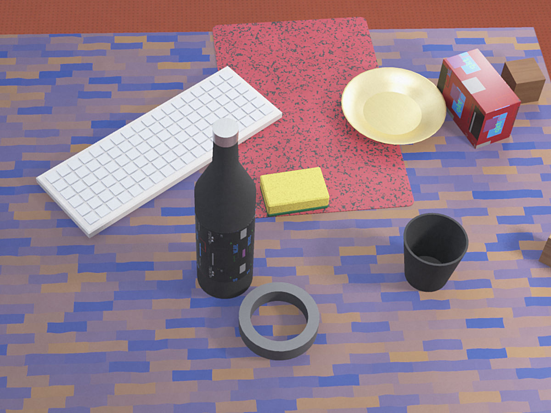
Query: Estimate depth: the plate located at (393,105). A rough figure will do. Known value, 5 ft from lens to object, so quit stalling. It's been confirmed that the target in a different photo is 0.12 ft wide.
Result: From what you told me, 5 ft.
